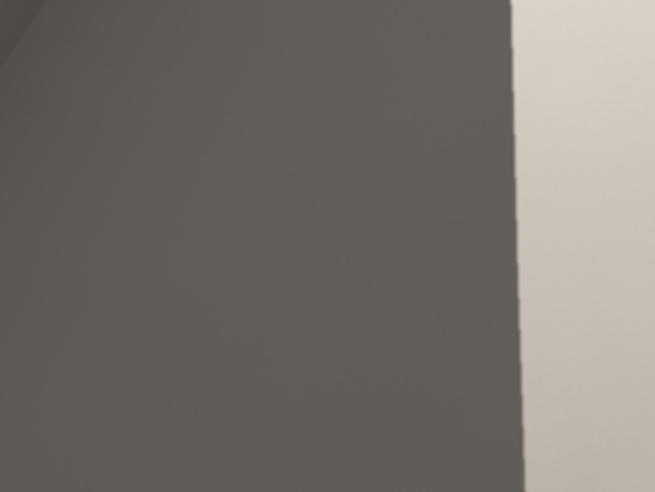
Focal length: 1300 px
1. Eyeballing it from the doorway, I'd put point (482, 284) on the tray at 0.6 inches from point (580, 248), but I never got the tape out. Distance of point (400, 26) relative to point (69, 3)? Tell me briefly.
The Euclidean distance from point (69, 3) to point (400, 26) measures 2.1 inches.
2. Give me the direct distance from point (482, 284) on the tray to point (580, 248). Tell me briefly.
Measured in 3D, the distance from point (482, 284) on the tray to point (580, 248) is 0.7 inches.
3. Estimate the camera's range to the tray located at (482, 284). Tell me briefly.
The distance from the camera to the tray located at (482, 284) is 8.7 inches.
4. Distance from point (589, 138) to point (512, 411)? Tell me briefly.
The vector from point (512, 411) to point (589, 138) has a length of 2 inches.
